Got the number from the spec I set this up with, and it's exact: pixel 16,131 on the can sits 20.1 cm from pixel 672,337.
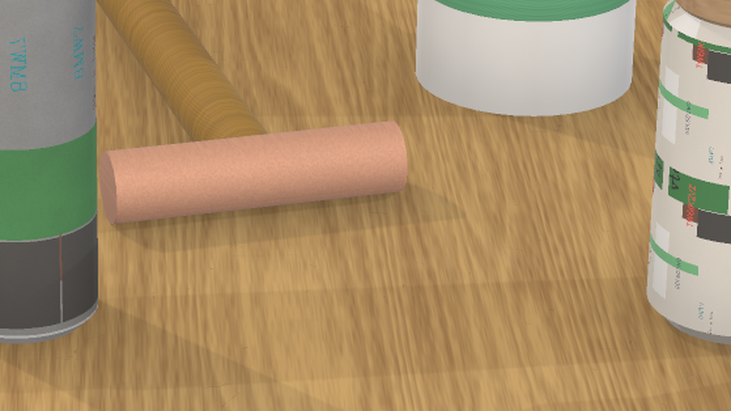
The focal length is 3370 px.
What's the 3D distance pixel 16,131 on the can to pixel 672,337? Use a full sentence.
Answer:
Between pixel 16,131 on the can and pixel 672,337, the distance is 20.1 cm.
